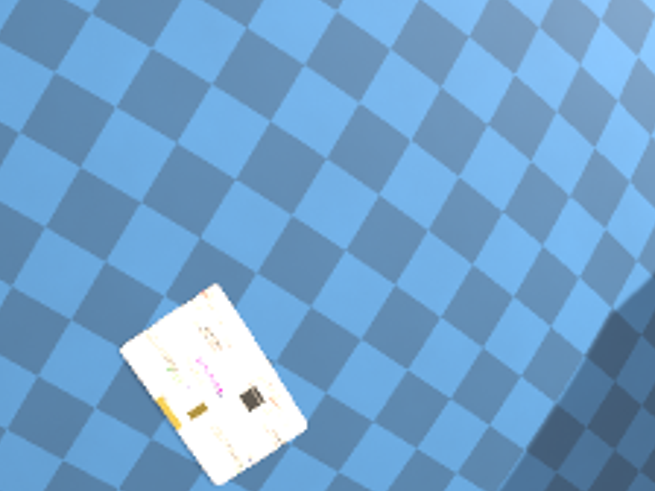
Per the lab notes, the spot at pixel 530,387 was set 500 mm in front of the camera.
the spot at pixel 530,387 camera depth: 500 mm
